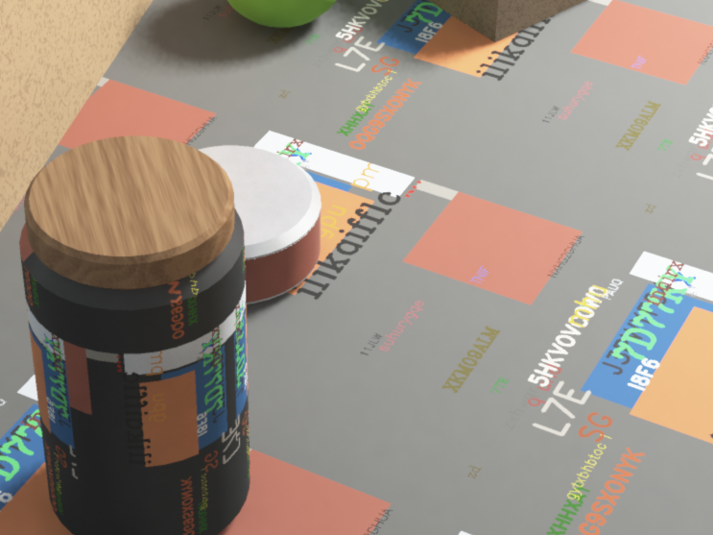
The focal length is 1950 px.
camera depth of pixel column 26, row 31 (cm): 91.6
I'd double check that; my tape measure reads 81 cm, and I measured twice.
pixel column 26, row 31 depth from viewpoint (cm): 81
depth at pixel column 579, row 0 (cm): 96.6
